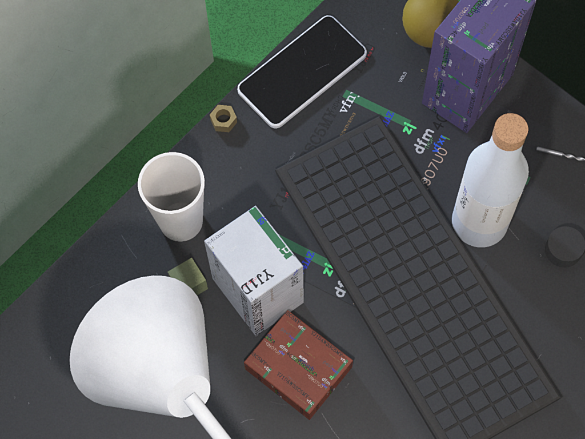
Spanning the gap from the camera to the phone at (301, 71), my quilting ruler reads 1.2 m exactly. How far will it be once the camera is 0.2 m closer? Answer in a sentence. That comes to 1 m.
